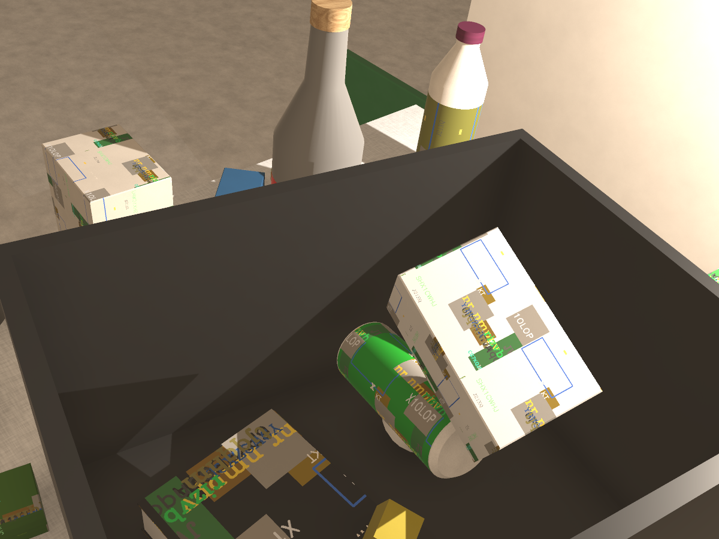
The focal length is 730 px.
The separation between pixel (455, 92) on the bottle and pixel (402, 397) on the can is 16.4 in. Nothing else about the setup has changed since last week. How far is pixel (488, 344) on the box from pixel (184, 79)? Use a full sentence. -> As the crow flies, pixel (488, 344) on the box to pixel (184, 79) is 96.2 in.
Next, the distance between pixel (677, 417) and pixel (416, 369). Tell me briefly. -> Between pixel (677, 417) and pixel (416, 369), the distance is 7.3 in.
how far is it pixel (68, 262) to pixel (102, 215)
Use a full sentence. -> In the real scene, pixel (68, 262) and pixel (102, 215) are separated by 5.6 in, point to point.
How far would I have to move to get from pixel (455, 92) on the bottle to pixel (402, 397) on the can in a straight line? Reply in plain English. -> Straight-line distance, pixel (455, 92) on the bottle to pixel (402, 397) on the can: 16.4 in.
